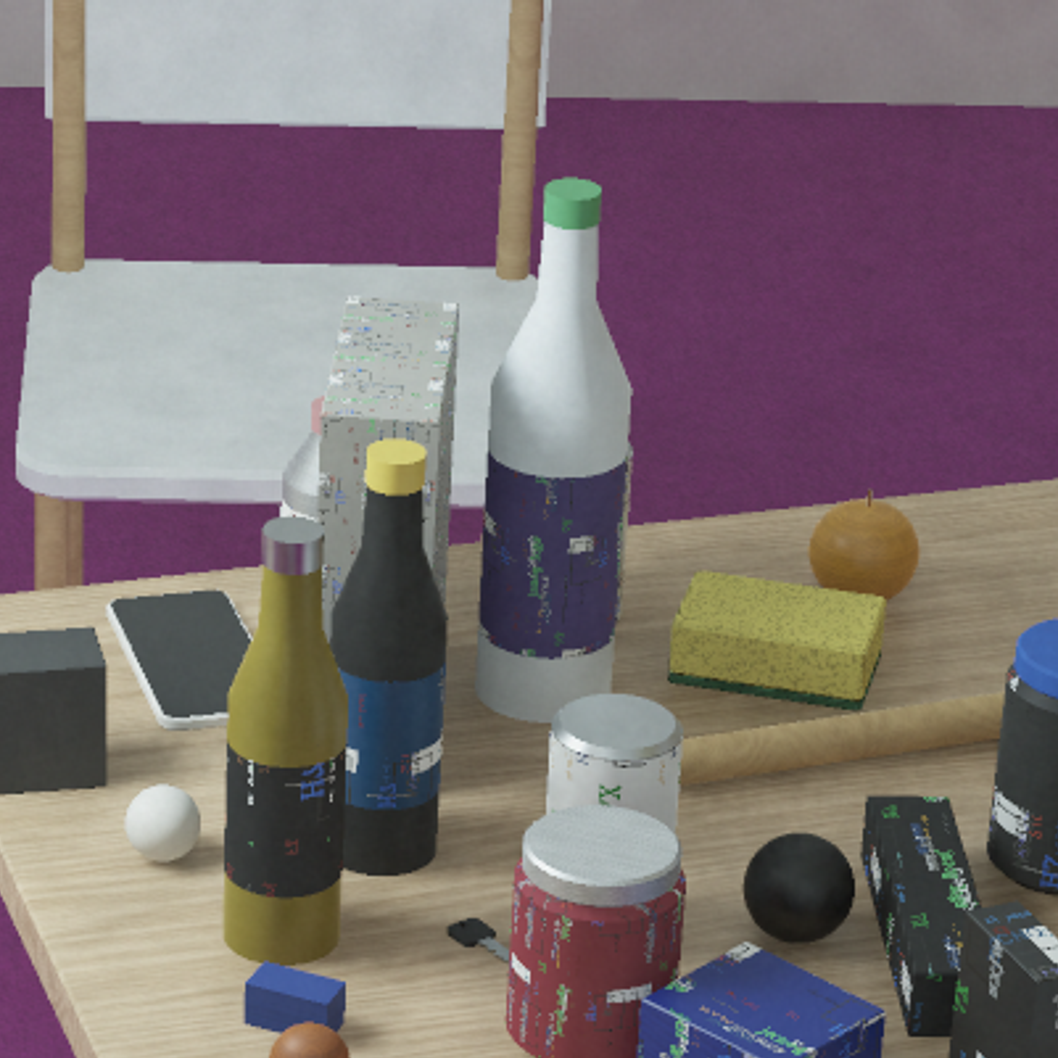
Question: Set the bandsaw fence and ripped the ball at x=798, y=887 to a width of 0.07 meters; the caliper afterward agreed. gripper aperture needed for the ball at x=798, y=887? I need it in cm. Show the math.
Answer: True size ≈ 7.0 cm (given)
No estimate is needed, so the answer is 7.0 cm.
